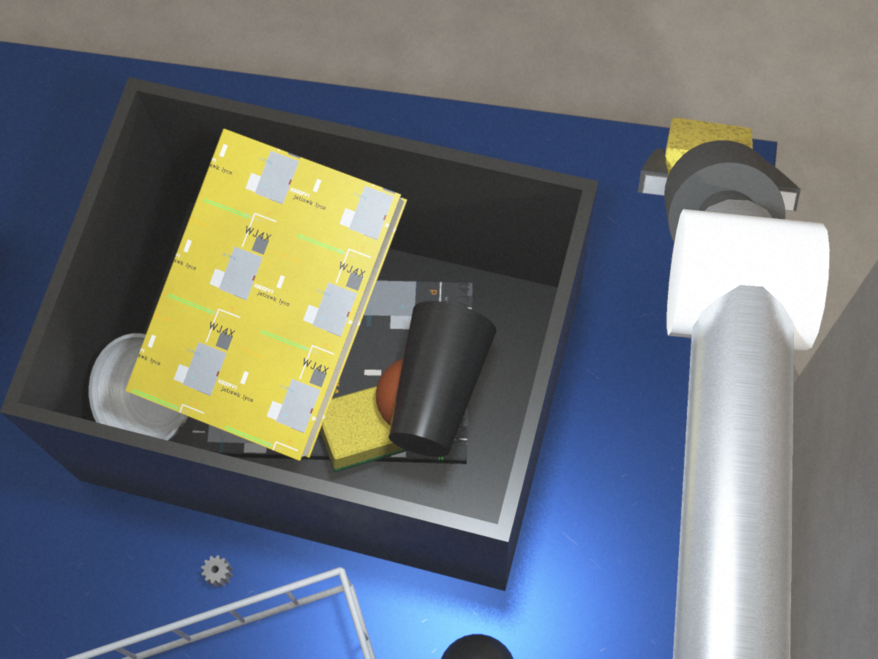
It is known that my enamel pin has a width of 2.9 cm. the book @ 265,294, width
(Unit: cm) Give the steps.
Distance from the camera ≈ 108.9 cm
Endpoints: (174, 260), (357, 330)
Apparent size = √((357 − 174)² + (330 − 260)²) = 196 px
Focal length ≈ 1380 px
True size = distance from the camera × apparent size ÷ focal length = 108.9 × 196 ÷ 1380 = 15.5 cm
